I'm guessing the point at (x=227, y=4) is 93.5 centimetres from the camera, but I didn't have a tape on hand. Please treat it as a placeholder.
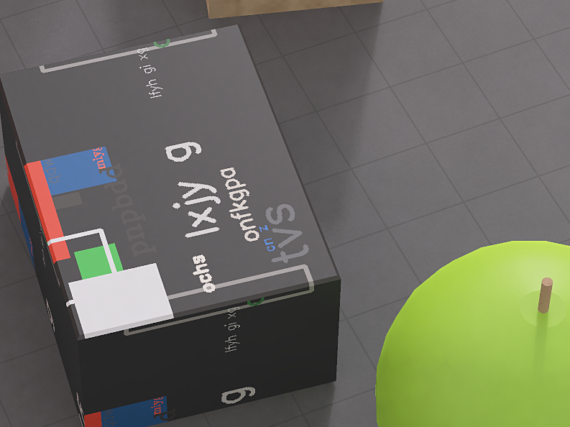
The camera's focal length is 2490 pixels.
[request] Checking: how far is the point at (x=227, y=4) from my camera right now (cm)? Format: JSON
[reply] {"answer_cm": 71.3}
